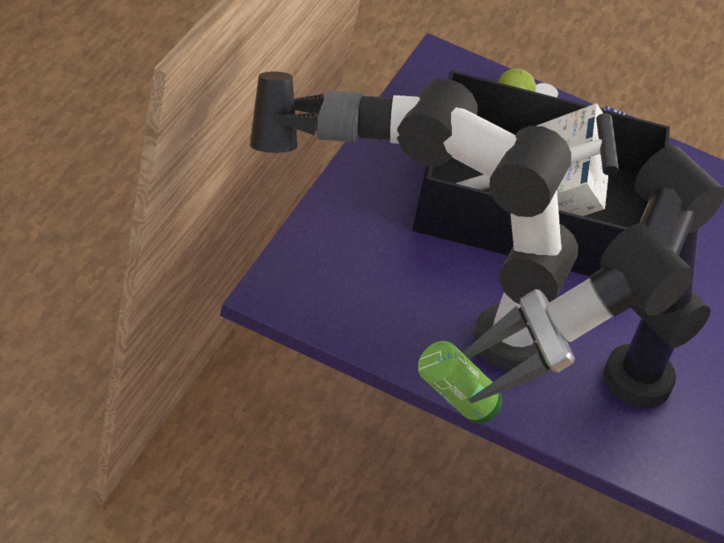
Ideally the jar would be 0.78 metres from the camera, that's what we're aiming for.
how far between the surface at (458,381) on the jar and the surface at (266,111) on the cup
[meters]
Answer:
0.57 metres
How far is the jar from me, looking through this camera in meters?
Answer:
2.53 metres
